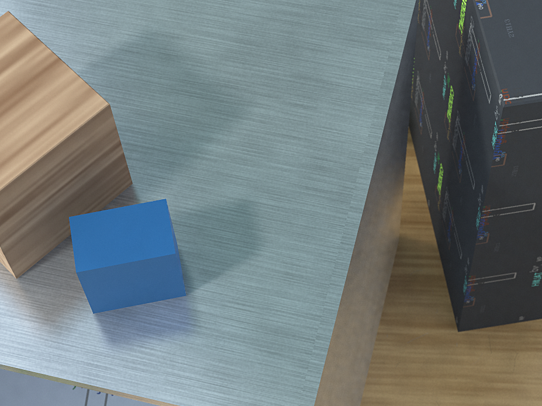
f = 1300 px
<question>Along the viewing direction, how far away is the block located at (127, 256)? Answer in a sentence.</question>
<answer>The camera depth at the block located at (127, 256) is 44.8 centimeters.</answer>
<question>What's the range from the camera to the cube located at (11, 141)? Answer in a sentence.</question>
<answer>Relative to the camera, the cube located at (11, 141) sits at a depth of 44.6 centimeters.</answer>
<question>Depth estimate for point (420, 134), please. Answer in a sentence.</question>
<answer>Point (420, 134) sits 74.5 centimeters from the camera.</answer>
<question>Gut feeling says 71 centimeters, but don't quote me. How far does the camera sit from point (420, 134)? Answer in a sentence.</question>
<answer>Relative to the camera, point (420, 134) sits at a depth of 74.5 centimeters.</answer>
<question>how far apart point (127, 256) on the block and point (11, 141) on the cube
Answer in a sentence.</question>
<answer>The straight-line distance between point (127, 256) on the block and point (11, 141) on the cube is 5.6 centimeters.</answer>
